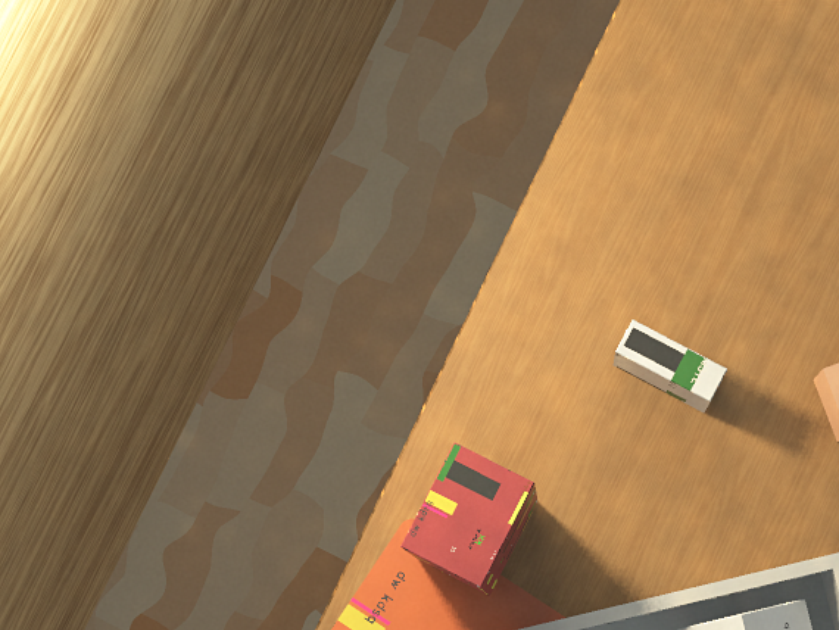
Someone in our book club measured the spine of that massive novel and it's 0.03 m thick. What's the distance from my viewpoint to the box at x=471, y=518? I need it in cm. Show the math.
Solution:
Physical size ≈ 7.2 cm
Edges: (428, 496), (515, 541)
Apparent size = sqrt((515 - 428)^2 + (541 - 496)^2) = 98 px
Focal length ≈ 2020 px
Distance from the camera = focal length * physical size / apparent size = 2020 * 7.2 / 98 = 148.4 cm
